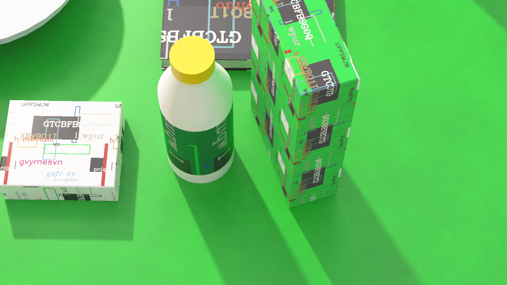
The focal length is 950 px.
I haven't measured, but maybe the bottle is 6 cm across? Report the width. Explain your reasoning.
Distance from the camera ≈ 66.6 cm
Endpoints: (160, 110), (233, 108)
Size in the image = √((233 − 160)² + (110 − 108)²) = 73 px
Physical size = distance from the camera × size in the image ÷ focal length = 66.6 × 73 ÷ 950 = 5.1 cm
